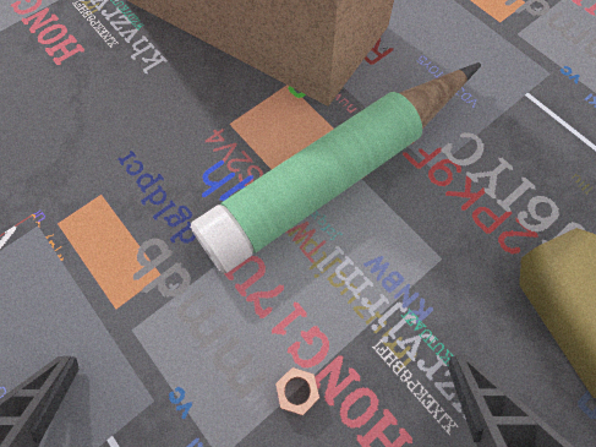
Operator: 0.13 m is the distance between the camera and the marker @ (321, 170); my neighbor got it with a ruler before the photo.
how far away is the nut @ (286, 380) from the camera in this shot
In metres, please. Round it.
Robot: Depth: 0.12 m.
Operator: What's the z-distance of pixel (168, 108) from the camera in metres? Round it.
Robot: The depth is 0.16 m.
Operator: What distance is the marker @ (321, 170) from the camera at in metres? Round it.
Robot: Depth: 0.13 m.
